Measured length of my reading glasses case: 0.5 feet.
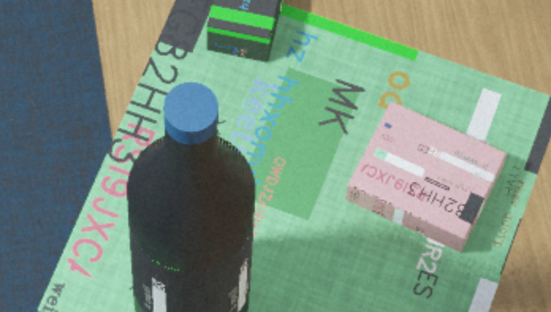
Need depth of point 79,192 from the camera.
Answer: Looks like 7.5 feet.
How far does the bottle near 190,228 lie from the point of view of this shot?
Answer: Somewhere near 4.5 feet.
